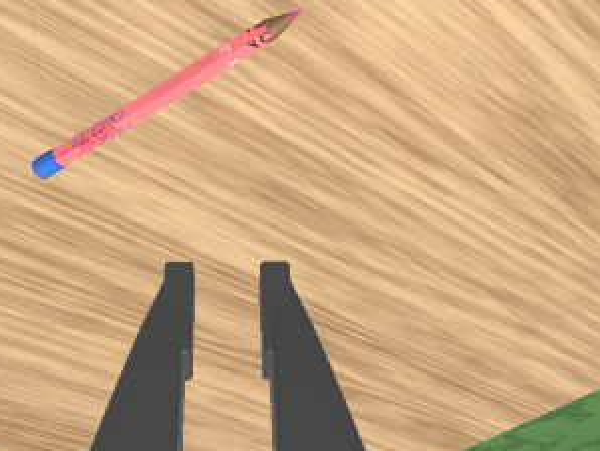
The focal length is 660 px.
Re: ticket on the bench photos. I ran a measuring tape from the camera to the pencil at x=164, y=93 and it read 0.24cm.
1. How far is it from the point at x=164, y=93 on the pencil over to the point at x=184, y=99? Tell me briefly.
Straight line: 1.2cm.
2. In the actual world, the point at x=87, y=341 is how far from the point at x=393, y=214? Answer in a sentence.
The distance is about 15.8cm.
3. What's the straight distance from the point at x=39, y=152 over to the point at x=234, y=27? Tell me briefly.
Around 8.4cm, point to point.
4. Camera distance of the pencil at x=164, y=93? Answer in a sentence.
I think there's been a mix-up: it looks like 20.1cm, not 0.24cm.
